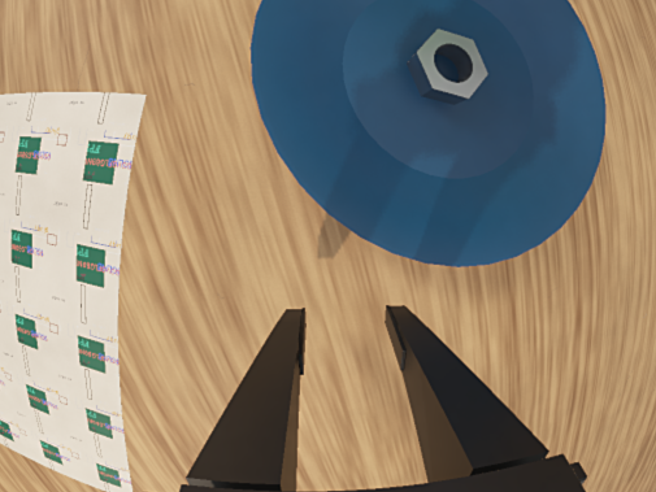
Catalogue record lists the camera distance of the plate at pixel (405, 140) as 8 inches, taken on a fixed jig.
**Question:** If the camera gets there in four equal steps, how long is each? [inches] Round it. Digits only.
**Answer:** 2

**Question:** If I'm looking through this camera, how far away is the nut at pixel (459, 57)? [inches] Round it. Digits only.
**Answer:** 7

